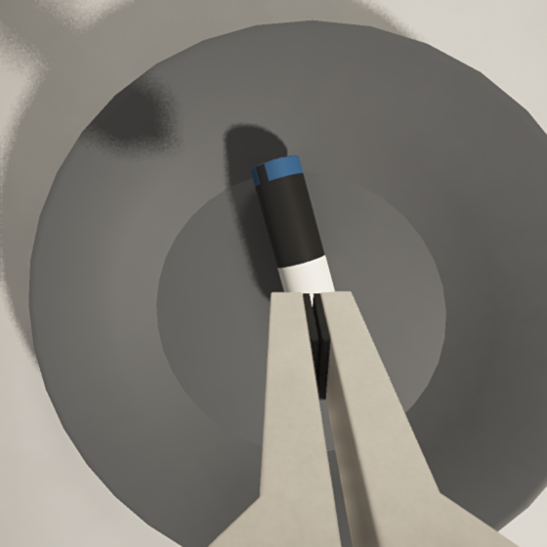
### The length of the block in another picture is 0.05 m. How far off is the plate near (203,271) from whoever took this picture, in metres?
0.167 m

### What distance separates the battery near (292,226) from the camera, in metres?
0.138 m

